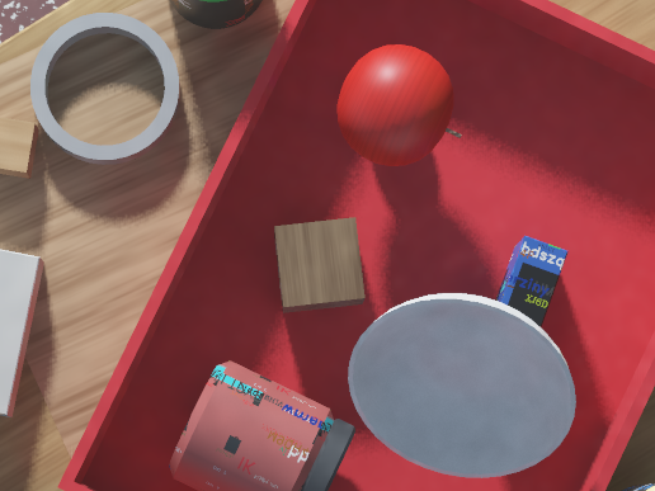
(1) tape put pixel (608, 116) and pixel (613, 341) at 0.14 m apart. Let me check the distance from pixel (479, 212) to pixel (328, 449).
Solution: 0.19 m
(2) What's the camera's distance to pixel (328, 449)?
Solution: 1.67 m
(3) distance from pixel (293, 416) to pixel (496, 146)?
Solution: 0.22 m
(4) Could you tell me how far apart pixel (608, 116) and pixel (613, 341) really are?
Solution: 0.14 m
